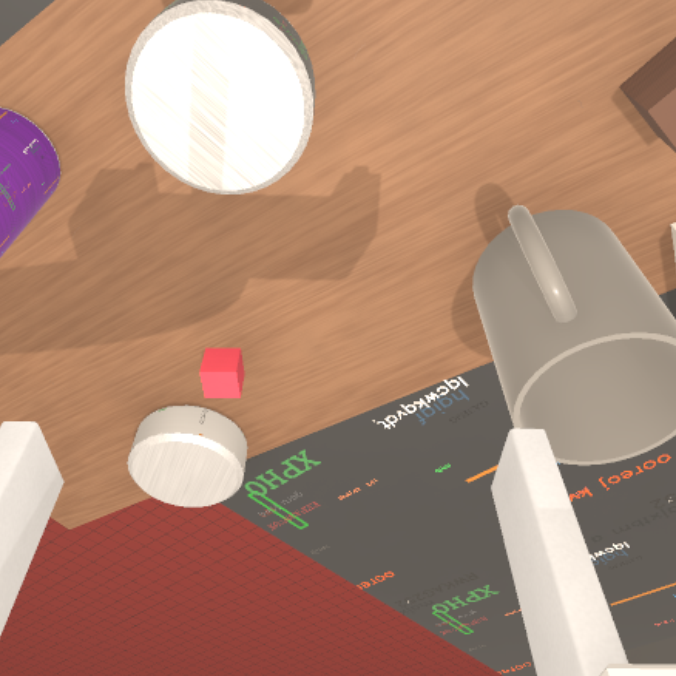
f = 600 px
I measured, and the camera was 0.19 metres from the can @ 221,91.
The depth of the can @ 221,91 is 0.19 metres.
